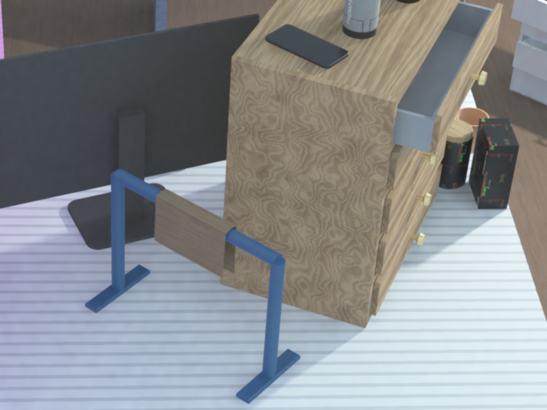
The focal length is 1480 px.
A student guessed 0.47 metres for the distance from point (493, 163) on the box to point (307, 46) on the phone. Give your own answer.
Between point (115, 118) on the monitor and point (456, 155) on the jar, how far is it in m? 0.77
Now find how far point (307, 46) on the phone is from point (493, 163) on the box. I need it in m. 0.65
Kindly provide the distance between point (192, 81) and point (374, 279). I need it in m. 0.55
